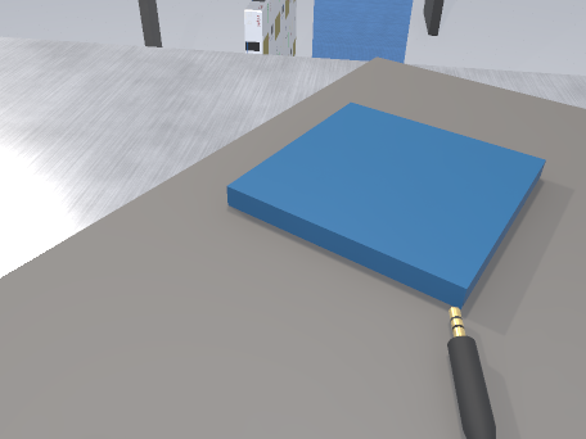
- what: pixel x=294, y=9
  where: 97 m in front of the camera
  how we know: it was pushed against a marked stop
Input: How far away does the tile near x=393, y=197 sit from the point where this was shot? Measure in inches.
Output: 8.1 inches
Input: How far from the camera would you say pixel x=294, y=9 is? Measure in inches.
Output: It looks closer to 96.9 inches, so I'd double-check that 97 m.
